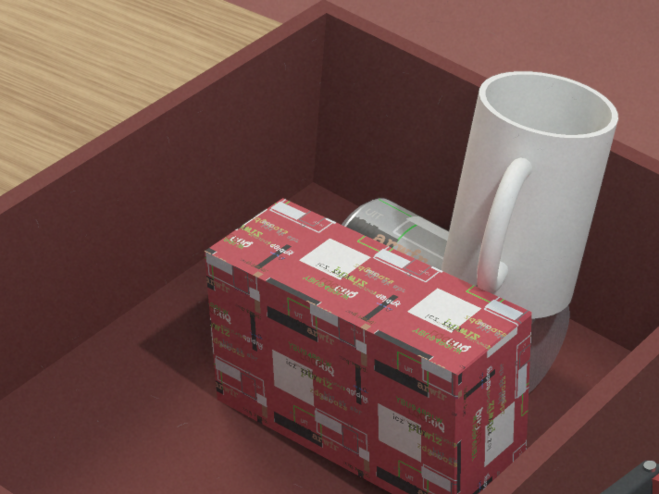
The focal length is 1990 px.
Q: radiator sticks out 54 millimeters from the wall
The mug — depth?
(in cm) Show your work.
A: Physical size ≈ 11.3 cm
Endpoints: (499, 296), (556, 76)
Size in the image = √((556 − 499)² + (296 − 76)²) = 227 px
Depth = focal length × physical size / size in the image = 1990 × 11.3 / 227 = 99.1 cm
